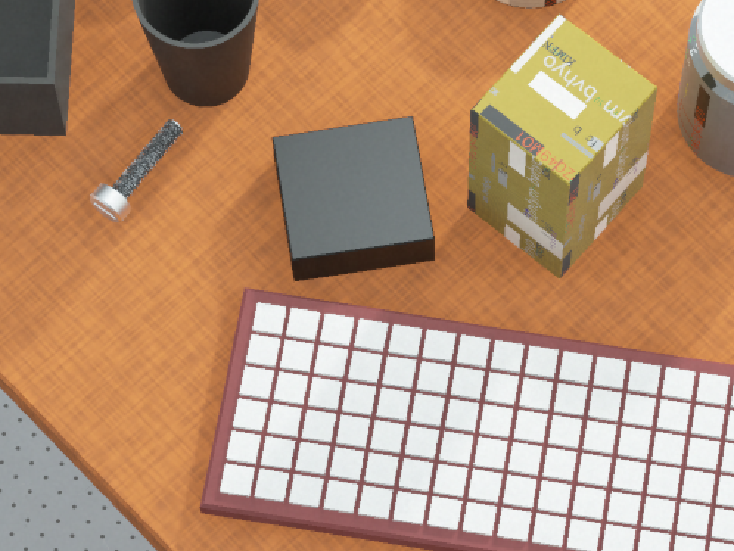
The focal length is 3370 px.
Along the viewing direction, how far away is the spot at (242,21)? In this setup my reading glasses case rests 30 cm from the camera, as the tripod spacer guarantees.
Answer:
~191 cm
